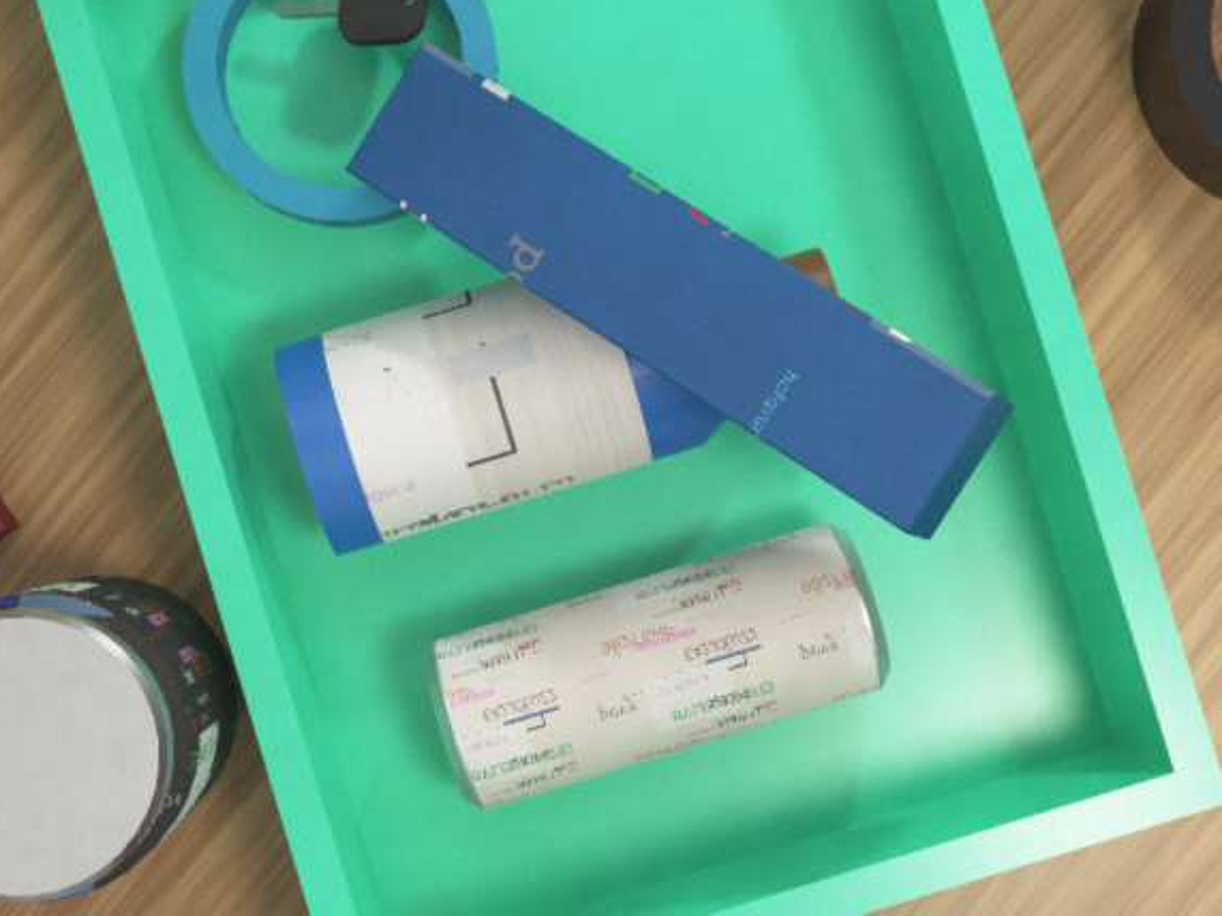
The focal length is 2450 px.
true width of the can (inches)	2
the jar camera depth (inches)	25.2
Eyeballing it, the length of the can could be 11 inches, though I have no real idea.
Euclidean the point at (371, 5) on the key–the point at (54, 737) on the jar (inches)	9.7
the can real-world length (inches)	5.2
